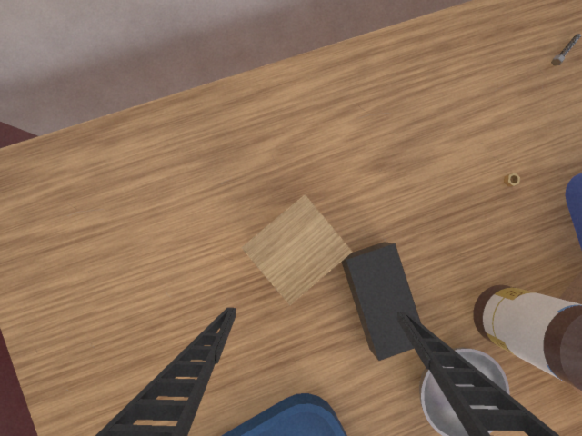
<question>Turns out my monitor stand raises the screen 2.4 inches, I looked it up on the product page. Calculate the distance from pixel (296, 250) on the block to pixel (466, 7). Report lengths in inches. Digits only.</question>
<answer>13.5</answer>
